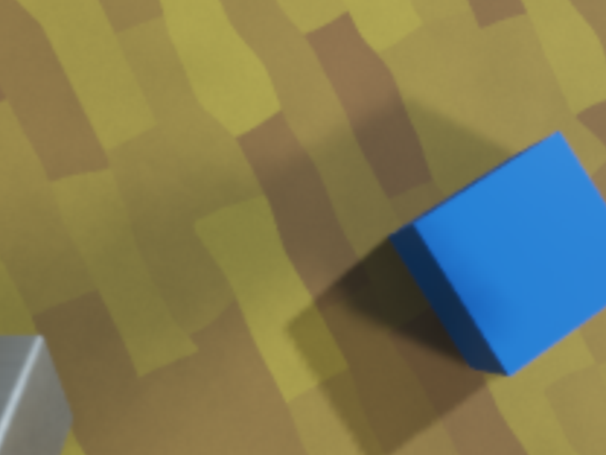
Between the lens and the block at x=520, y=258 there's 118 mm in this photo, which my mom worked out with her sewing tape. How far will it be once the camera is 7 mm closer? It works out to 111 mm.
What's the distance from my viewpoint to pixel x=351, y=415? Depth: 131 mm.
